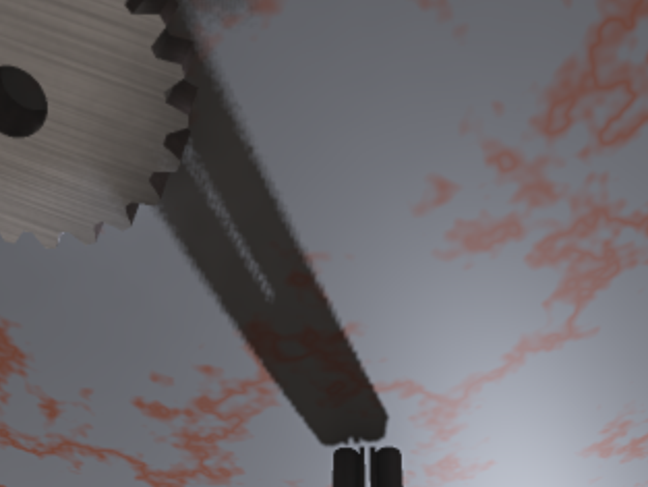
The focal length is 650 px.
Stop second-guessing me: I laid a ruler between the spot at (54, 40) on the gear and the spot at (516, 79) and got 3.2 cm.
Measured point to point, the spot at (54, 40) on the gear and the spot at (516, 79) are 3.2 cm apart.
